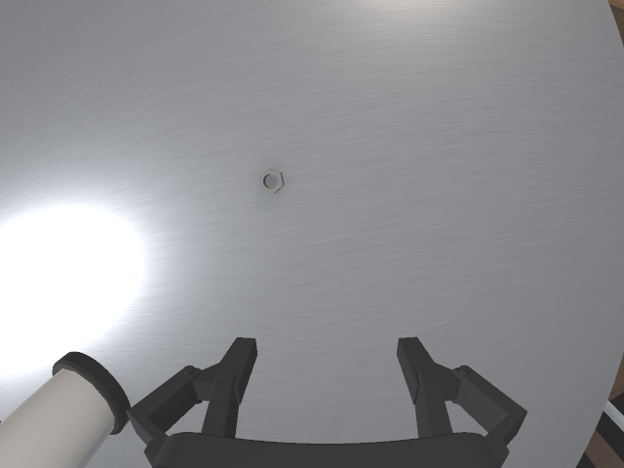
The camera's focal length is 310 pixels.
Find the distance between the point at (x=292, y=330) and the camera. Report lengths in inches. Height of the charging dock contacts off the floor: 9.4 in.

Around 7.6 in.

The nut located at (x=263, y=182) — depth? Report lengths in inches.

Around 6.7 in.

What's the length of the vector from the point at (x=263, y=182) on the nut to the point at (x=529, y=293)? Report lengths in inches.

Around 7.8 in.

